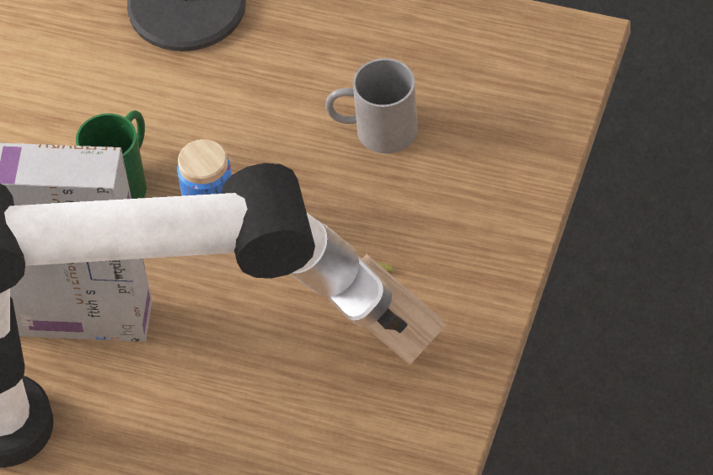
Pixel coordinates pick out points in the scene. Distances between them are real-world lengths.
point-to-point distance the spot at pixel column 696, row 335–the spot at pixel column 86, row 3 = 1.18 metres
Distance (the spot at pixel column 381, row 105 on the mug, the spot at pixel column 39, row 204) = 0.5 metres
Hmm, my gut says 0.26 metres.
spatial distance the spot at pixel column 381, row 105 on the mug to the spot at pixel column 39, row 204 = 0.5 metres
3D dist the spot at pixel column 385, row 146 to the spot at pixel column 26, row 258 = 0.65 metres
